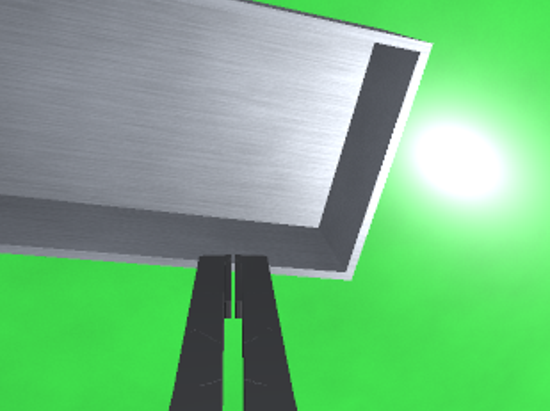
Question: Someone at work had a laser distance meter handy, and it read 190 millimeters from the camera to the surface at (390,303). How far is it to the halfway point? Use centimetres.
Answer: 9.5 centimetres

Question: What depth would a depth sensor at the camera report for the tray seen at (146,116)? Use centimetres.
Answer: approx. 13 centimetres

